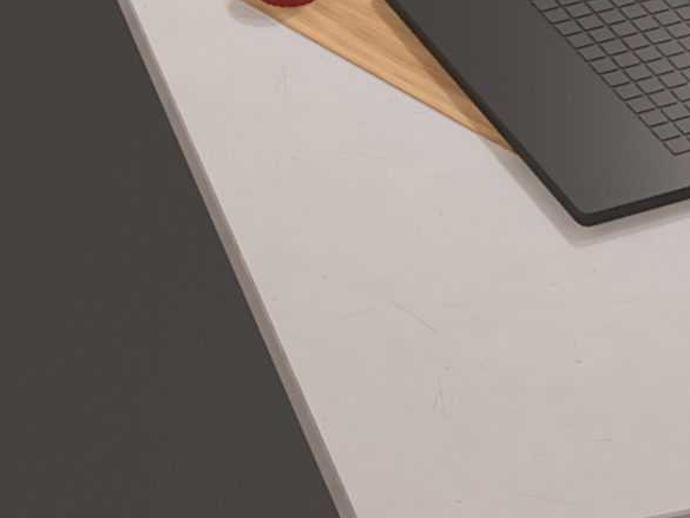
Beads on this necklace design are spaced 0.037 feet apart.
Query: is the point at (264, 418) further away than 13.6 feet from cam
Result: no
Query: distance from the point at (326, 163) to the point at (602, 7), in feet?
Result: approx. 0.9 feet
